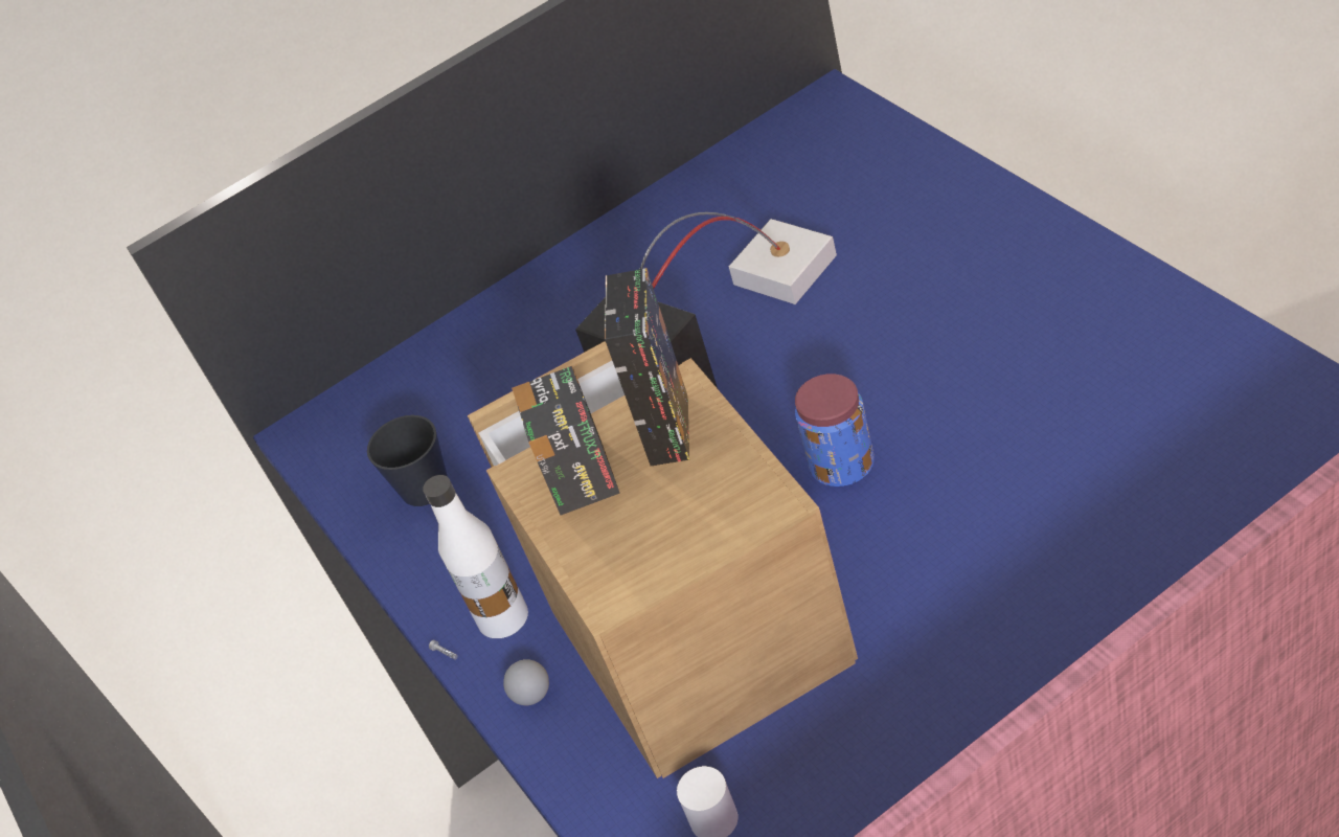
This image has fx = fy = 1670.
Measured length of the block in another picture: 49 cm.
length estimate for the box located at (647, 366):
20 cm
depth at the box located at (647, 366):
156 cm
